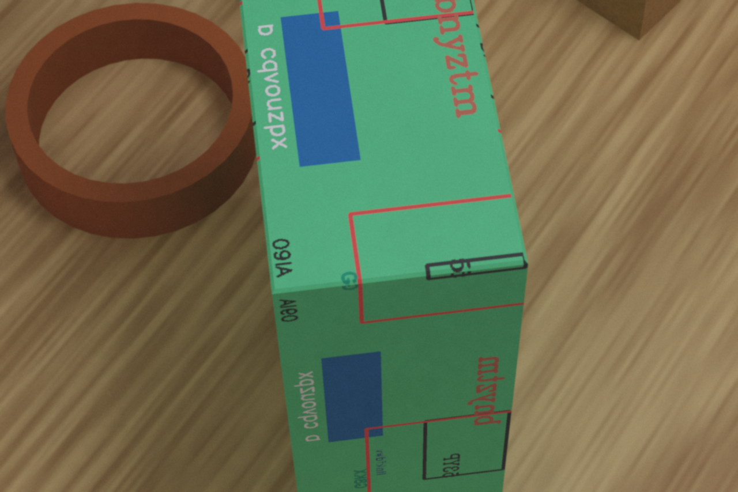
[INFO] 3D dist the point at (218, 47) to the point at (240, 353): 12 centimeters.
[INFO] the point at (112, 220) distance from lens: 62 centimeters.
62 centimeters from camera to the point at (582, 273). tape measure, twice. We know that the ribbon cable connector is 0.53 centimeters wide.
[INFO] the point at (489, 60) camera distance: 67 centimeters.
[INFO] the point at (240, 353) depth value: 60 centimeters.
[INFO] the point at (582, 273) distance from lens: 62 centimeters.
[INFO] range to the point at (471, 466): 49 centimeters.
